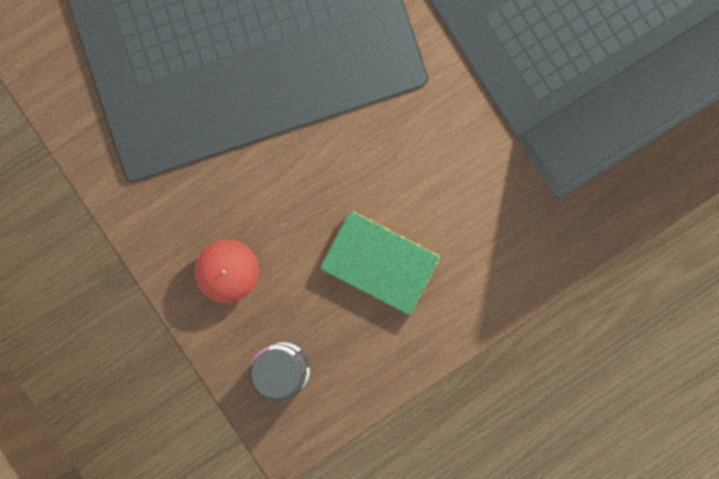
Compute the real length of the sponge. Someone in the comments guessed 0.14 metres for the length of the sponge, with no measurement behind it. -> 0.11 metres.
